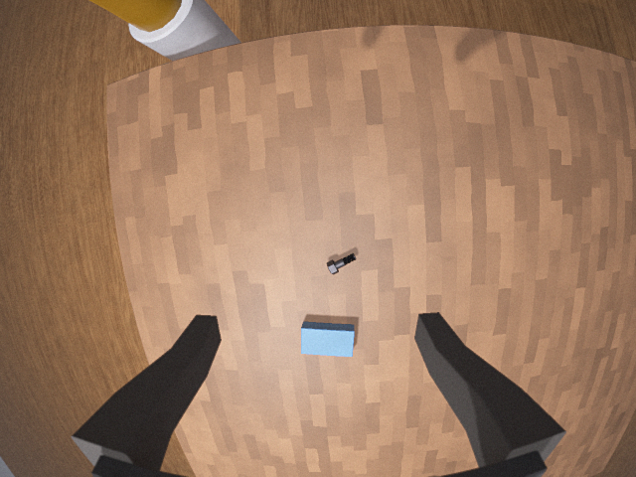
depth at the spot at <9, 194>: 1.06 metres.
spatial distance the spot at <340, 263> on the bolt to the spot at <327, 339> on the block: 0.08 metres.
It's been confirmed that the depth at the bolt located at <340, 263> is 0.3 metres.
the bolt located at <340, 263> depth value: 0.3 metres.
